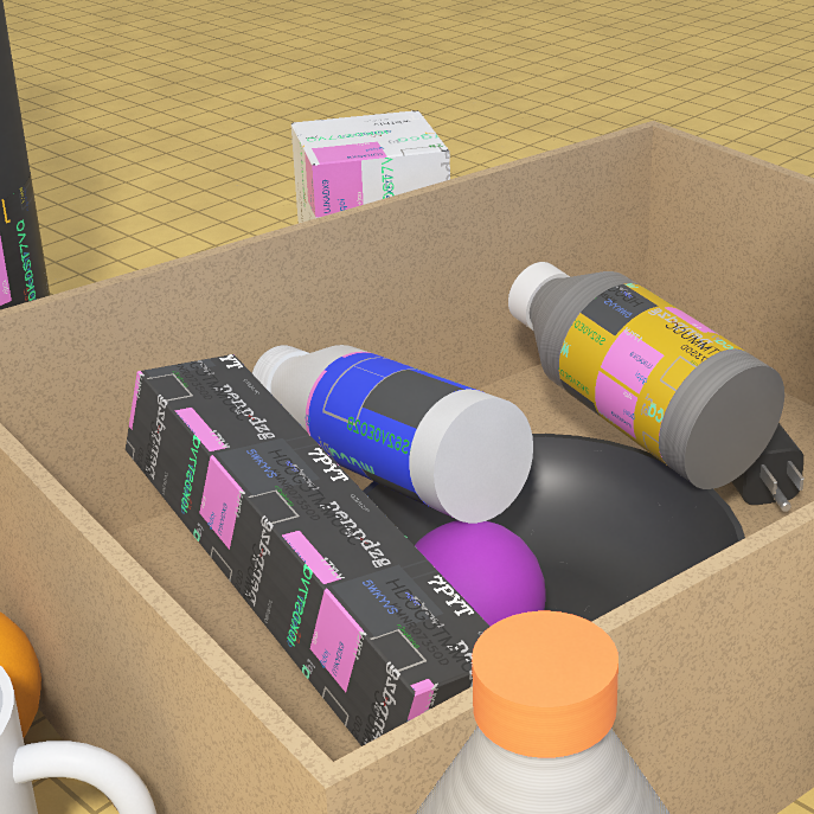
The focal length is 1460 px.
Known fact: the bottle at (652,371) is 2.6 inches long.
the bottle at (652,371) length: 2.6 inches
